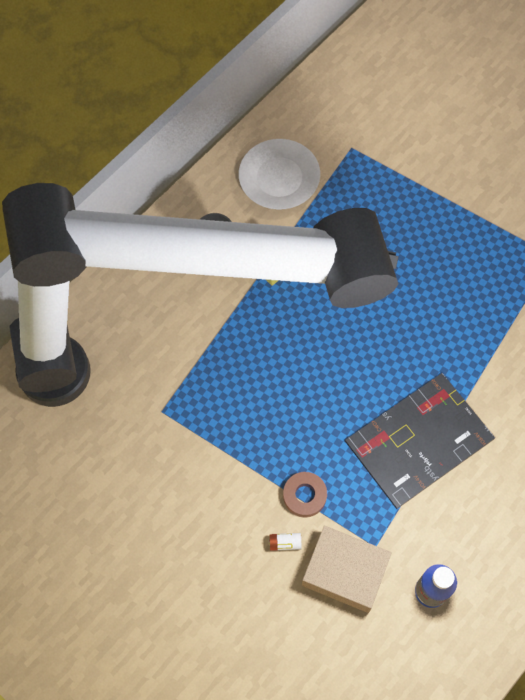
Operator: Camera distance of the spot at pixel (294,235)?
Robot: 1.33 m.
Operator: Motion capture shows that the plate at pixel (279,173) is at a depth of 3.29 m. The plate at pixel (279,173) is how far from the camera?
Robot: 3.29 m.
